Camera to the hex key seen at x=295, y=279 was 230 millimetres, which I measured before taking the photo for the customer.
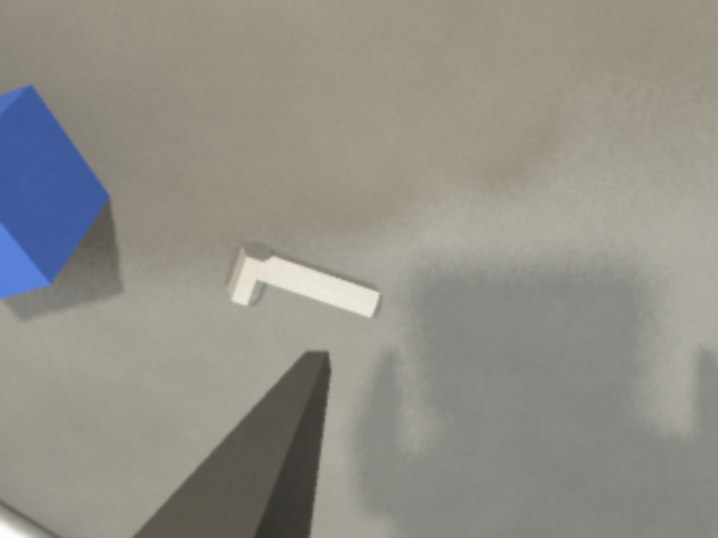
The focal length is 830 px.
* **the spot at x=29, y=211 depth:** 200 millimetres
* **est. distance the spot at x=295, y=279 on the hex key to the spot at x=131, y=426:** 94 millimetres
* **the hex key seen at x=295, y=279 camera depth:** 230 millimetres
